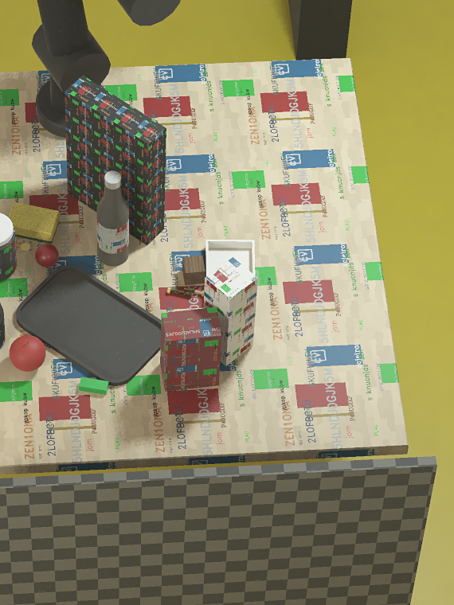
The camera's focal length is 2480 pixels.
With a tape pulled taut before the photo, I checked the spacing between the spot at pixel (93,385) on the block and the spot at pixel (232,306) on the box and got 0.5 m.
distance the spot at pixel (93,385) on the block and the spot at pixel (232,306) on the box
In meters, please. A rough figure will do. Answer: 0.5
